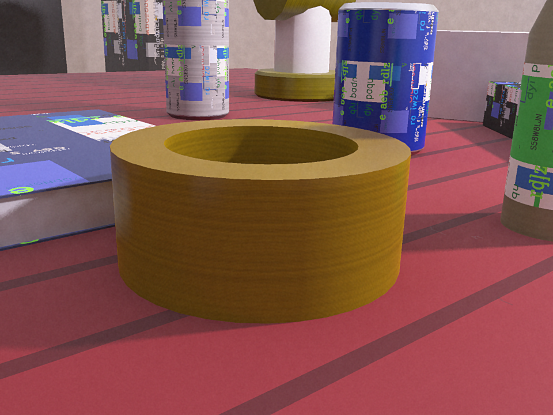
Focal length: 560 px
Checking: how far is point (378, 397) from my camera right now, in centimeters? ~14.5 cm
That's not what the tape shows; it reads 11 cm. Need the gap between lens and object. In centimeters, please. 11 cm
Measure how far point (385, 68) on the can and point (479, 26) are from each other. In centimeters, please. ~356.6 cm
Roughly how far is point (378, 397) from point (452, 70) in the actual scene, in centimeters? ~39.4 cm
